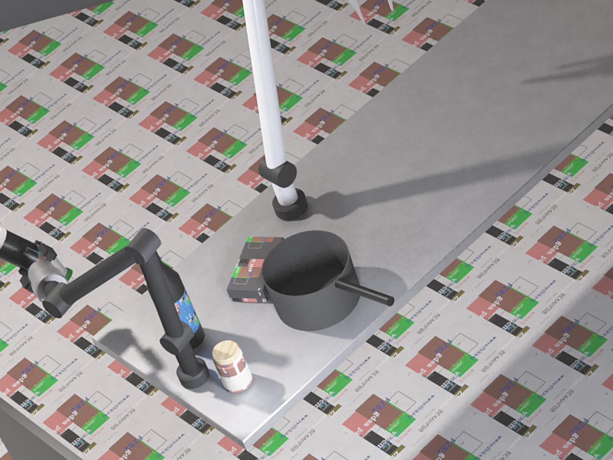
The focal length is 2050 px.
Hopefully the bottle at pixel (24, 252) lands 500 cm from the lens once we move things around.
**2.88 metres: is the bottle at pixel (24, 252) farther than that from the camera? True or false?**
true

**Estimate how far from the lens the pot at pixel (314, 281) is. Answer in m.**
4.59

